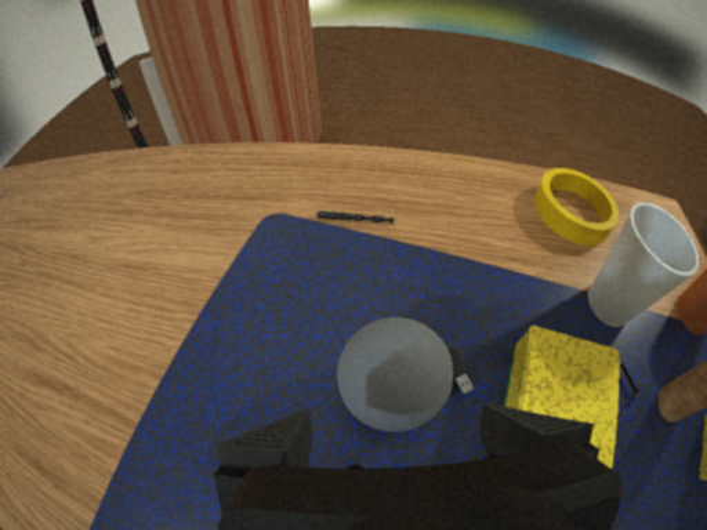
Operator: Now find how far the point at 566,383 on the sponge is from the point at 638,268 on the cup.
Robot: ~9.6 centimetres
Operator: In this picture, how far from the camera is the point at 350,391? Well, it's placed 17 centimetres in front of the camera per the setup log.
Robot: 17 centimetres
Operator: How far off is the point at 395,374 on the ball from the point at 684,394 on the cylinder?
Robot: ~22.9 centimetres
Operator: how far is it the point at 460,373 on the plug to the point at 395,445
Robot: ~6.2 centimetres
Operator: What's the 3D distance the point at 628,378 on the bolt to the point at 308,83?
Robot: ~173.7 centimetres
